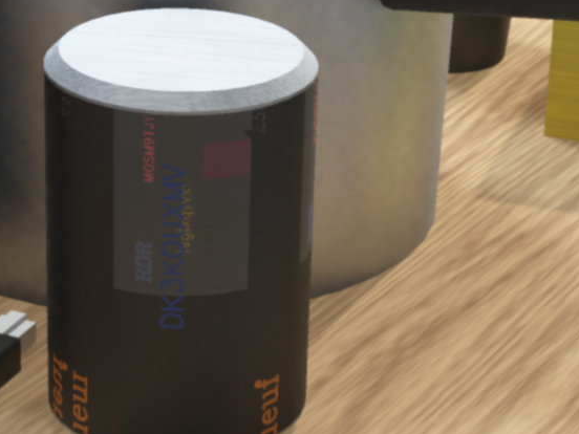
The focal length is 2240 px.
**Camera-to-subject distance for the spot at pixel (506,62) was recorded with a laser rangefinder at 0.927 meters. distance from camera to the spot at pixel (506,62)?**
0.927 meters

